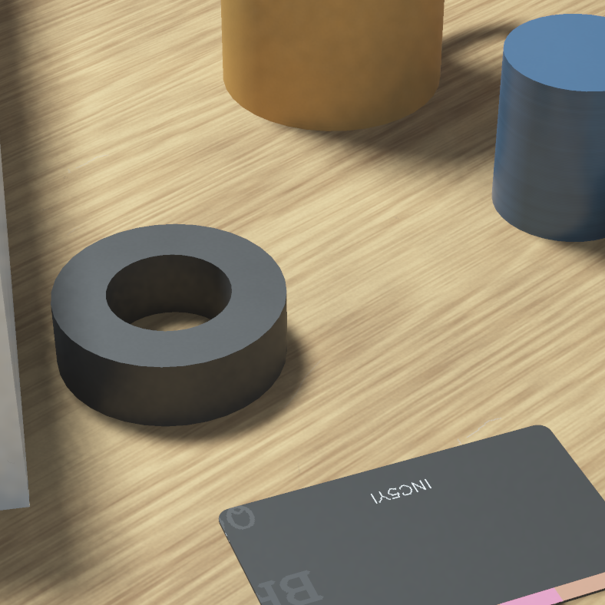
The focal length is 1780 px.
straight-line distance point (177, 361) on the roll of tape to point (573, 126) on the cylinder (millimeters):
129
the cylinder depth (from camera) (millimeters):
476
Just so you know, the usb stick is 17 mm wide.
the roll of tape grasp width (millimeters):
58
